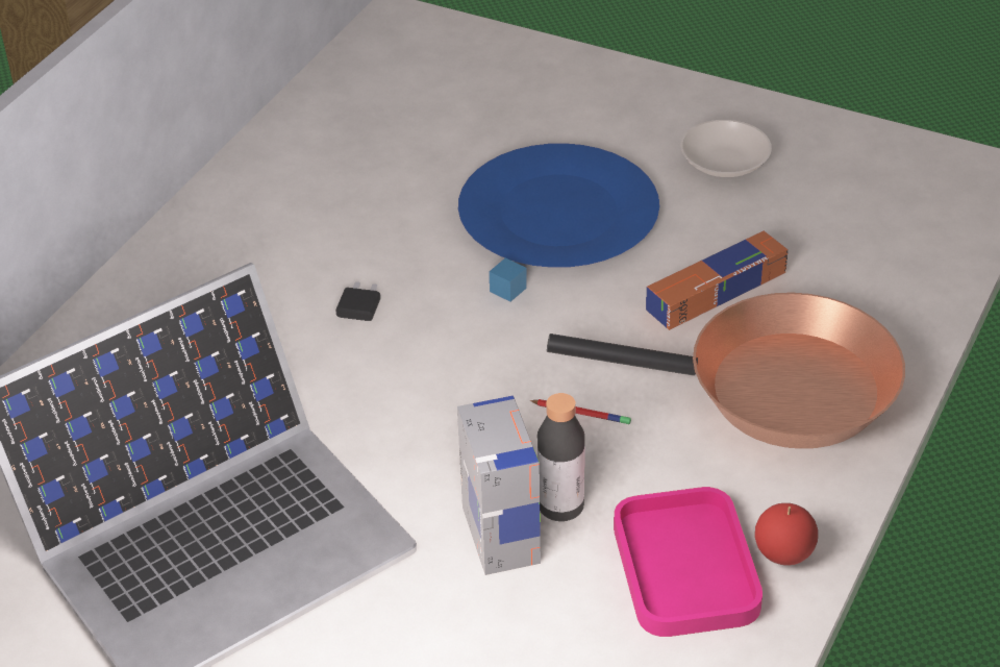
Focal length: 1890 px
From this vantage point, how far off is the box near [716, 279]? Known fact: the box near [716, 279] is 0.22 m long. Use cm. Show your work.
True size ≈ 22.0 cm, as given
Edges: (649, 312), (783, 246)
Apparent size = √((783 − 649)² + (312 − 246)²) = 149 px
Depth = focal length × true size / apparent size = 1890 × 22.0 / 149 = 279.1 cm
